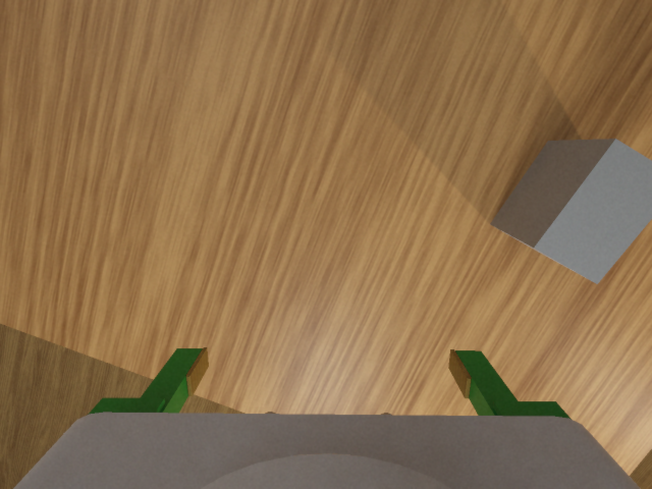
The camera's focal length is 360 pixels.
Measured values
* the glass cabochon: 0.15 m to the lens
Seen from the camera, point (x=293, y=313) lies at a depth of 0.318 m.
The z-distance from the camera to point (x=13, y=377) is 1.183 m.
